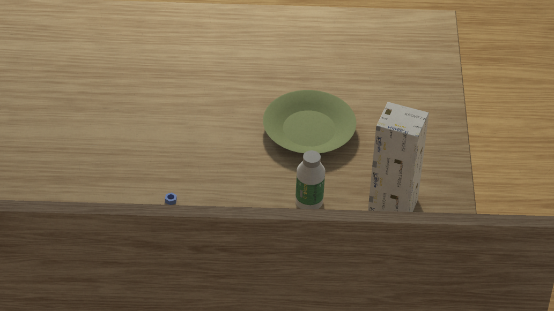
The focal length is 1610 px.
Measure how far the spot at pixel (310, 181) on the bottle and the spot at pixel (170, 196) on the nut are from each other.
0.8 feet
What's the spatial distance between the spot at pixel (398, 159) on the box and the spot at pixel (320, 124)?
1 foot
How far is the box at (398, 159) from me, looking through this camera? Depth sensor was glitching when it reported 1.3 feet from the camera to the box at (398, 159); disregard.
8.8 feet
